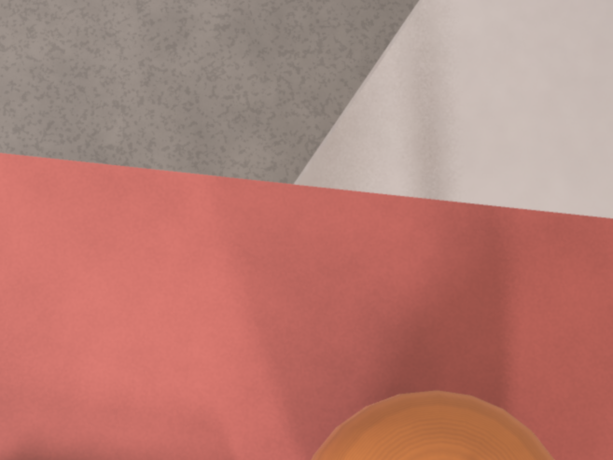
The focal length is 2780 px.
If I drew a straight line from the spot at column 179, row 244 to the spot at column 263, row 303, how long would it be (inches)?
about 1 inch

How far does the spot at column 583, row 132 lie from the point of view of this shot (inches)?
about 55 inches

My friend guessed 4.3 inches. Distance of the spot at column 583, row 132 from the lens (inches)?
about 55 inches

